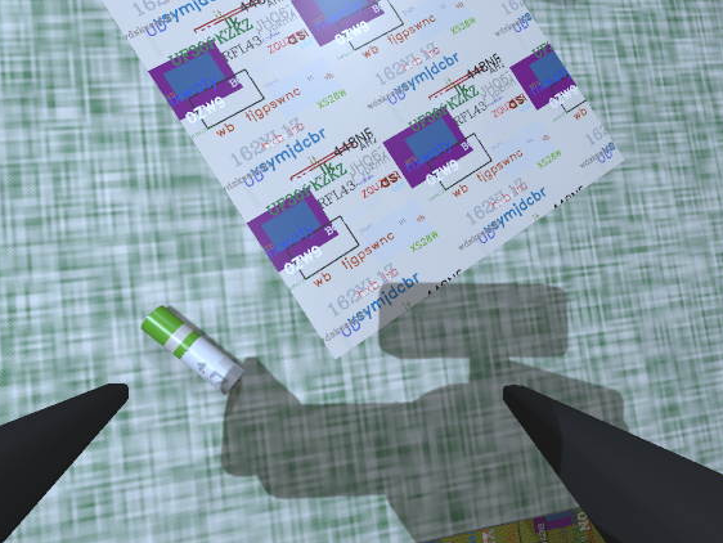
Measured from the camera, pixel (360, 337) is 0.23 m away.
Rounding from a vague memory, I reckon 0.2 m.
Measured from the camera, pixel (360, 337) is 0.23 m away.
